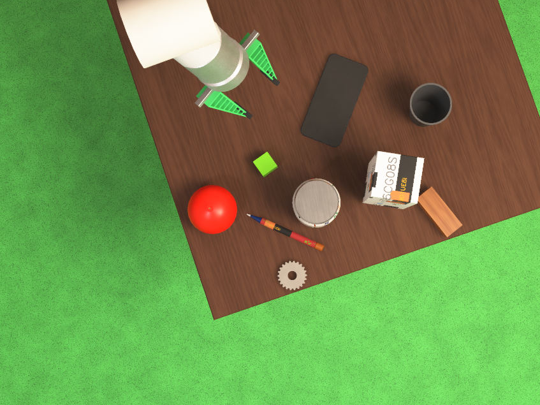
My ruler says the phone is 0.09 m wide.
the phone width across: 0.09 m
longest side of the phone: 0.19 m
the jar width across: 0.09 m
